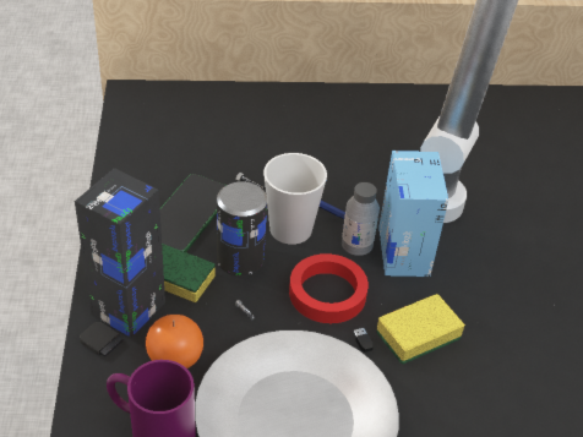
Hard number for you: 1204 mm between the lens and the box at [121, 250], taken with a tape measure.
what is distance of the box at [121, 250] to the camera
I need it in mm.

1204 mm, going by the figure you gave.

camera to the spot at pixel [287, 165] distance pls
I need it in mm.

1472 mm.

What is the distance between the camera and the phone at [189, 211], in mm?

It's 1517 mm away.

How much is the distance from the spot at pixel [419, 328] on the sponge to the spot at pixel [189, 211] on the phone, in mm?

I get 434 mm.

